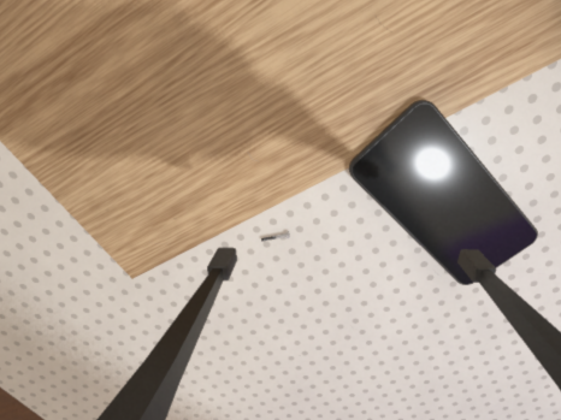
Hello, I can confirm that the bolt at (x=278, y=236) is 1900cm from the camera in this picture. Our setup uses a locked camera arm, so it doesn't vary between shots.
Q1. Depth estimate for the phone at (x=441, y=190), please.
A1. roughly 18.2cm

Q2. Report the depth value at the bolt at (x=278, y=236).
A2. About 22.2cm, going by the photo. Is 1900cm a typo?

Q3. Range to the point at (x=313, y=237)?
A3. roughly 22.3cm

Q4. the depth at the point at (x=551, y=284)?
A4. roughly 21.3cm

